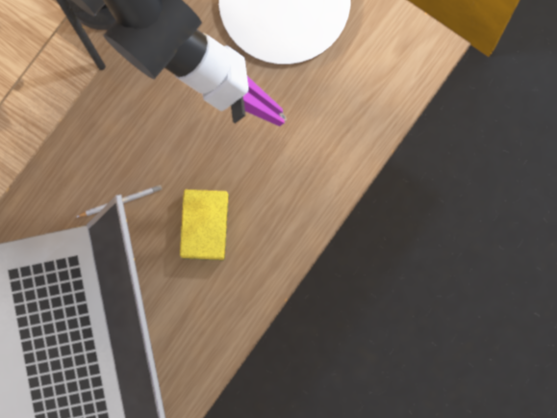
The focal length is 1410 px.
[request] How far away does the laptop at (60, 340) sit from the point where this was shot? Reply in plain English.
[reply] The distance between the lens and the laptop at (60, 340) is 2.17 m.
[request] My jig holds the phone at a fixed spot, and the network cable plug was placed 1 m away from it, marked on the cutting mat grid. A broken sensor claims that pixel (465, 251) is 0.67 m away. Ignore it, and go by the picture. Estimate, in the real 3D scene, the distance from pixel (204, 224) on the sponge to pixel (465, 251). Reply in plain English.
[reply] From pixel (204, 224) on the sponge to pixel (465, 251) it is 0.81 m.
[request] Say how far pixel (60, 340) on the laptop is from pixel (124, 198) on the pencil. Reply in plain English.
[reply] In the real scene, pixel (60, 340) on the laptop and pixel (124, 198) on the pencil are separated by 0.24 m, point to point.
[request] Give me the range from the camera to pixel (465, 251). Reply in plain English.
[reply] Measured from the camera, pixel (465, 251) is 2.81 m away.
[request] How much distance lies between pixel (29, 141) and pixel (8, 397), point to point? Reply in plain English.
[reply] A string stretched from pixel (29, 141) to pixel (8, 397) would measure 0.4 m.
